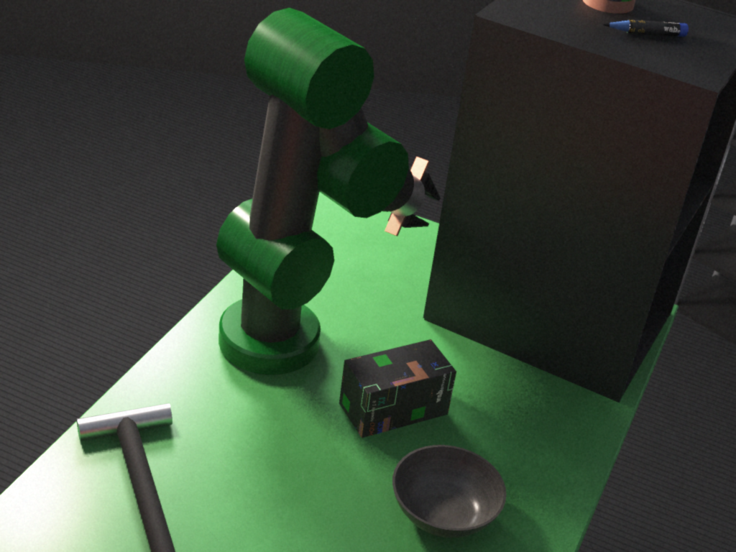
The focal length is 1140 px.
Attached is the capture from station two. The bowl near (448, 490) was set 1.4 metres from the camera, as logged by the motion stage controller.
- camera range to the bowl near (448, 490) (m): 1.4
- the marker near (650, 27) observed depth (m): 1.4
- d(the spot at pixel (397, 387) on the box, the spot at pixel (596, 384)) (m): 0.3
